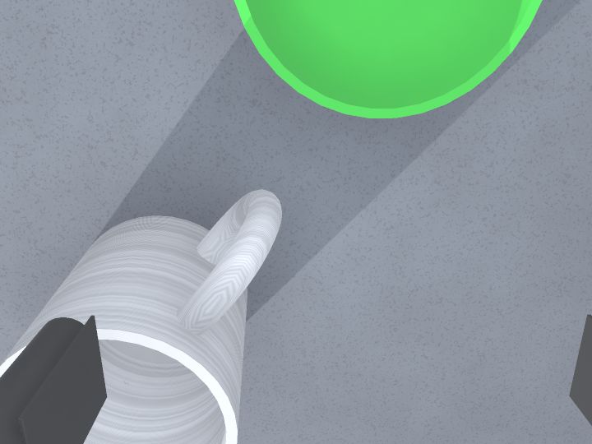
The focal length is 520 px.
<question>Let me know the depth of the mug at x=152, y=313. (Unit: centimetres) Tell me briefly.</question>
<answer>It's 13.5 centimeters away.</answer>
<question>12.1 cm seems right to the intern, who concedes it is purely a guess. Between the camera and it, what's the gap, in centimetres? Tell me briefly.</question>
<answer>It's 13.5 centimeters away.</answer>
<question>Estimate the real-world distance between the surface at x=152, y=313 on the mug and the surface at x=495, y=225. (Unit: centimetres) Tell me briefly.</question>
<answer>My estimate is 13.6 centimeters.</answer>
